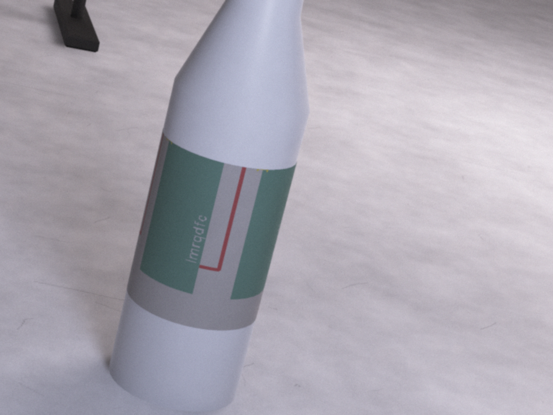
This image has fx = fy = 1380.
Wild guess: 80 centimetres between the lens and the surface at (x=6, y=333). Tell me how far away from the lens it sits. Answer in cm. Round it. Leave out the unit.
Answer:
64
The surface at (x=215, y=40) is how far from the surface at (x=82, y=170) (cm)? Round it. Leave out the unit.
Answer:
34
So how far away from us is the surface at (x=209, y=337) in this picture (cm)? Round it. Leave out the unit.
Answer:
60
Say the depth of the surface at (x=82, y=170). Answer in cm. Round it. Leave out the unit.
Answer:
89
